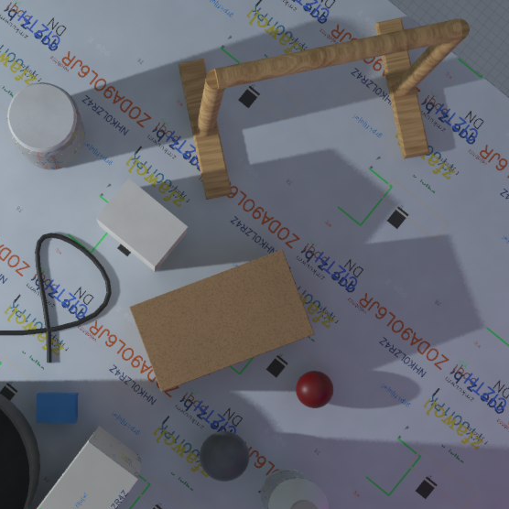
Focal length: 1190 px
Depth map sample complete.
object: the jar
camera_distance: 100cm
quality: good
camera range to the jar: 100cm
